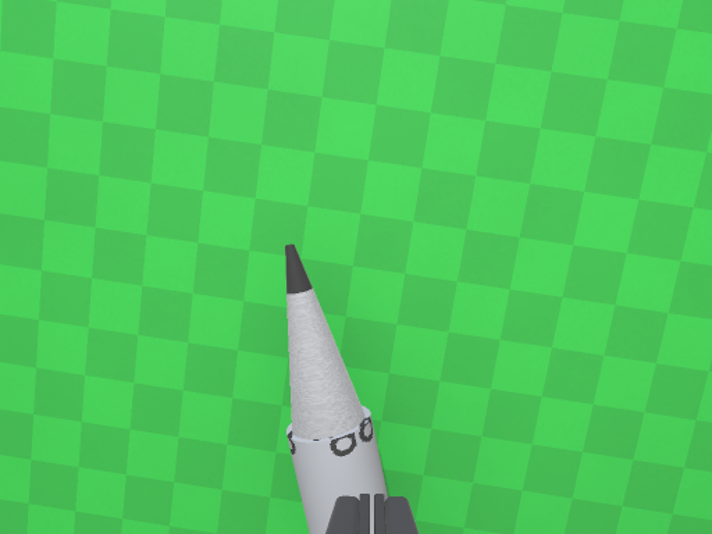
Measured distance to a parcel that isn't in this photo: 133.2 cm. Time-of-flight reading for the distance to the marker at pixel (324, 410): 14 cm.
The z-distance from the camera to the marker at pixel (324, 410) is 14 cm.
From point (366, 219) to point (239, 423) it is 6.5 cm.
